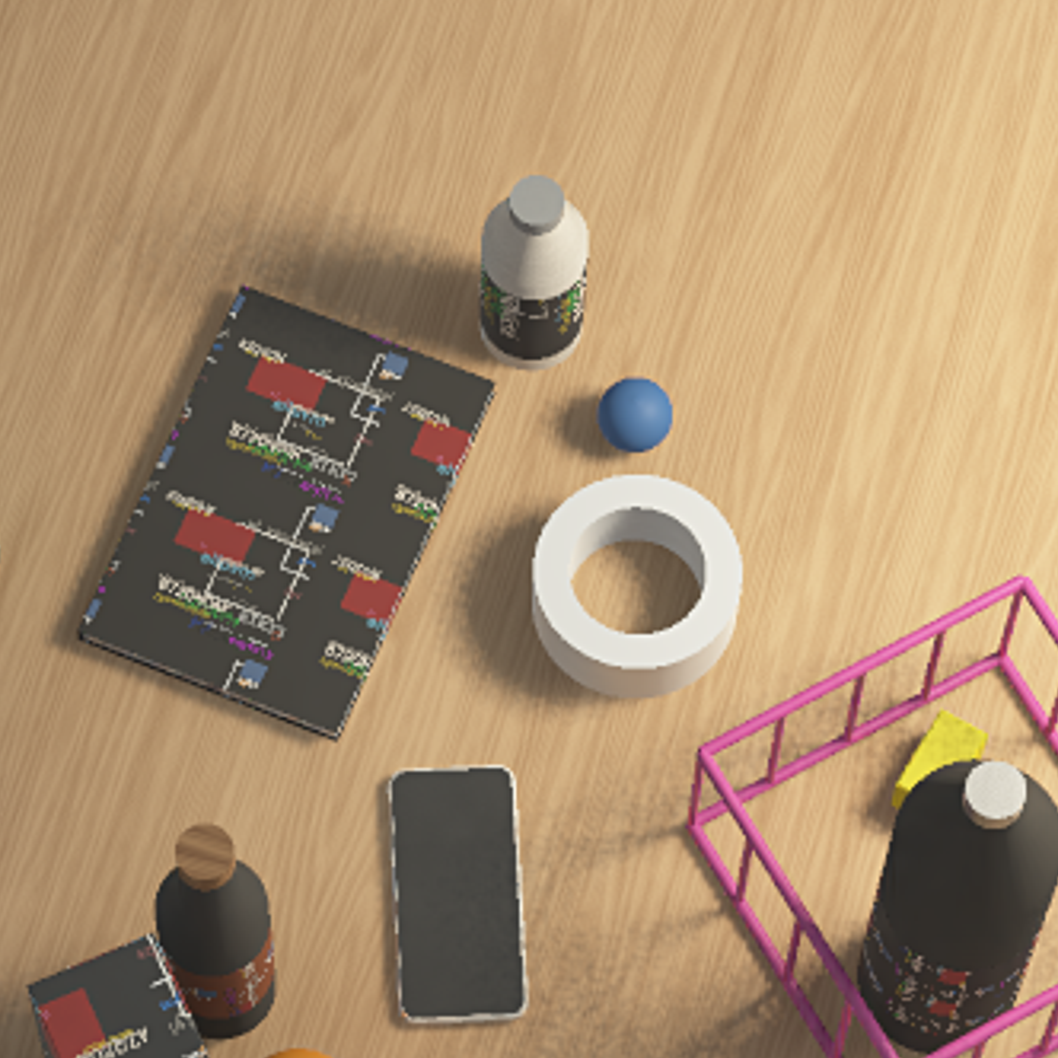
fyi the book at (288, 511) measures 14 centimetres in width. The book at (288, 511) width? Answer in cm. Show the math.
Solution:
True size ≈ 14.0 cm (your figure)
So the width is 14.0 cm.
